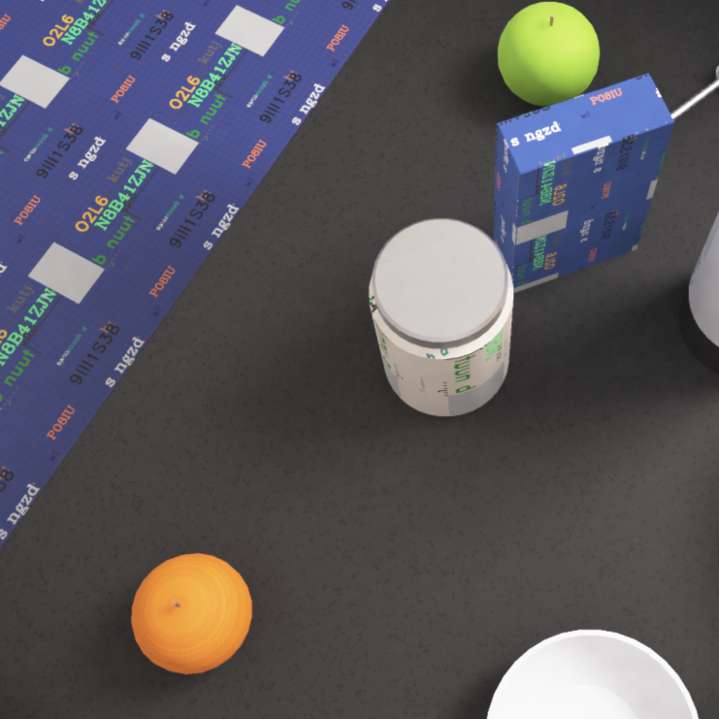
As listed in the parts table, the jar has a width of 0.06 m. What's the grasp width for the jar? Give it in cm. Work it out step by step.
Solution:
Physical size ≈ 6.0 cm, as given
No estimate is needed, so the answer is 6.0 cm.
